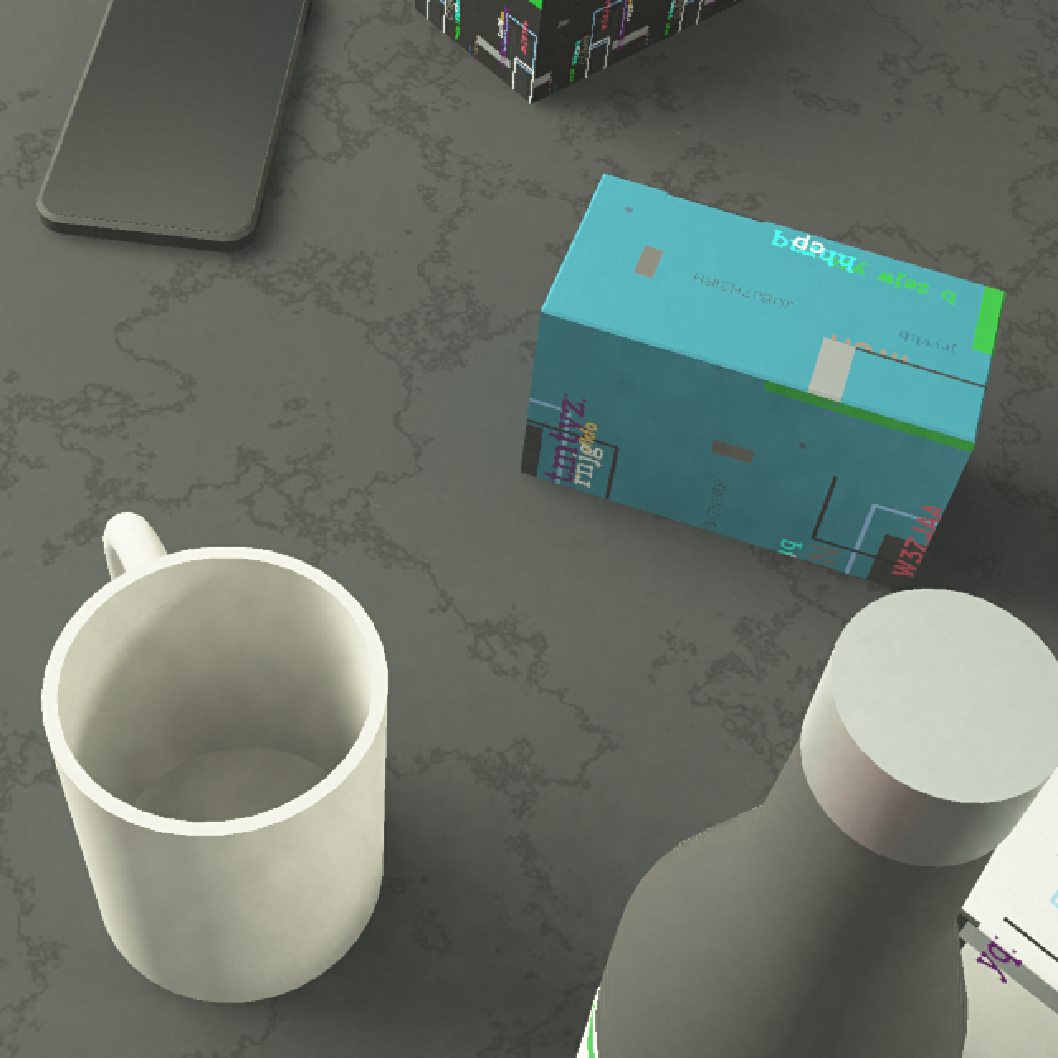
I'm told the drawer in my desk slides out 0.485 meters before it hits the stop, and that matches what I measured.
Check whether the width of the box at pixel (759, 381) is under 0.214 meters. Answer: yes
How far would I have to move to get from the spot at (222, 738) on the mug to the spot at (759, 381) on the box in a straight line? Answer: 0.171 meters
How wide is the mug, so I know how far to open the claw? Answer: 0.067 meters
